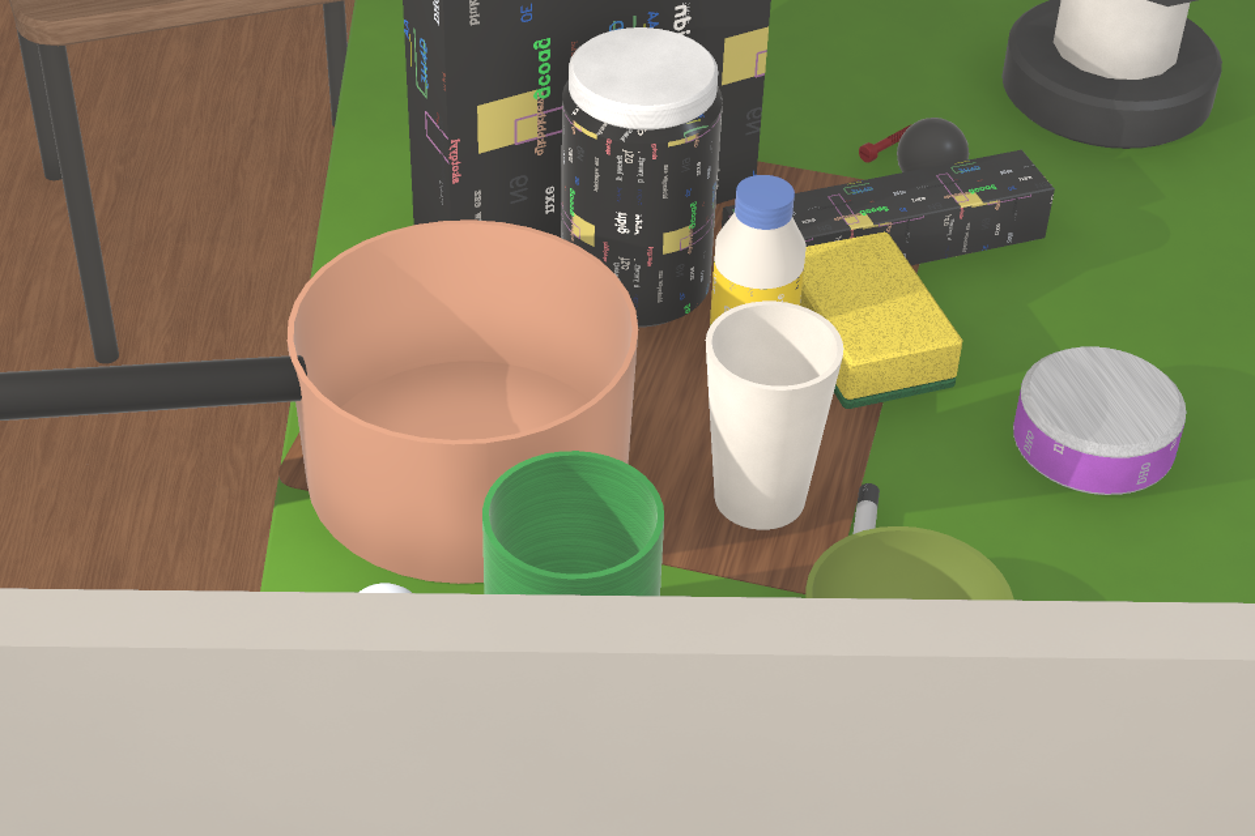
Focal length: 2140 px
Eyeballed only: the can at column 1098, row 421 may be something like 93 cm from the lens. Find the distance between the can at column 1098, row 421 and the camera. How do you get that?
True size: about 8.3 cm
Endpoints: (1019, 400), (1180, 441)
Size in pixels = sqrt((1180 - 1019)^2 + (441 - 400)^2) = 166 px
Distance = focal length * true size / size in pixels = 2140 * 8.3 / 166 = 107.0 cm
